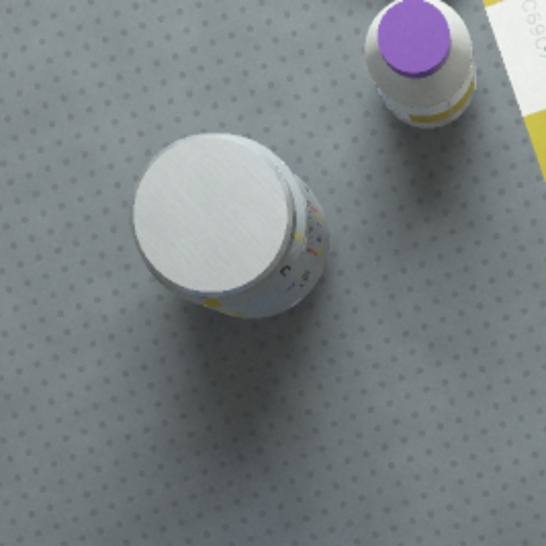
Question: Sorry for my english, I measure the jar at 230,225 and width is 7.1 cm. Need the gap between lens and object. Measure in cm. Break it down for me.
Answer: Real size = 7.1 cm (your figure)
Endpoints: (203, 305), (257, 144)
Size in the image = √((257 - 203)² + (305 - 144)²) = 170 px
Focal length ≈ 1770 px
Depth = focal length · real size / size in the image = 1770 · 7.1 / 170 = 73.9 cm
